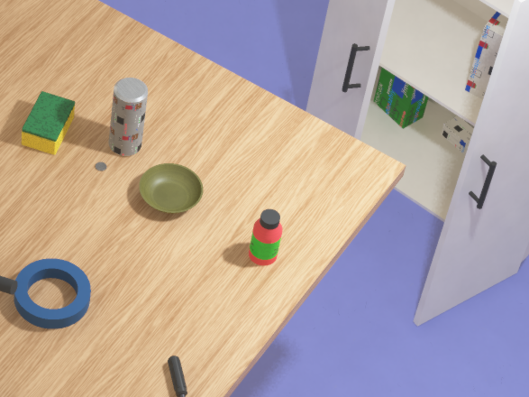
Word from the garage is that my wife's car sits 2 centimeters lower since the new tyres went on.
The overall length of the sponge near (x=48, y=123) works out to 10 centimeters.
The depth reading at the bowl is 313 centimeters.
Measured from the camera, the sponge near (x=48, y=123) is 314 centimeters away.
